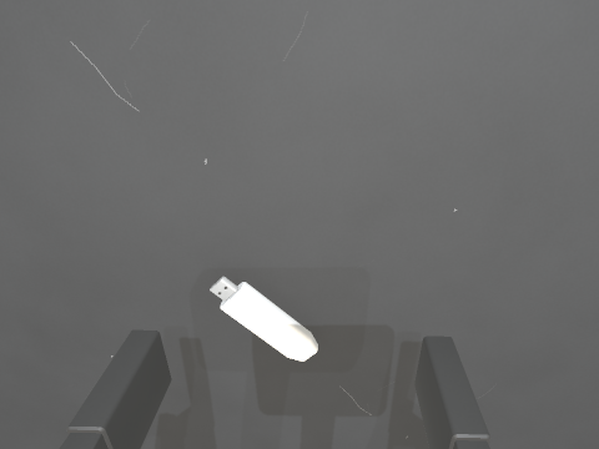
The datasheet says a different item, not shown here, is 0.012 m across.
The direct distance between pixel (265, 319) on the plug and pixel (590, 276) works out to 0.113 m.
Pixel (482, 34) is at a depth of 0.09 m.
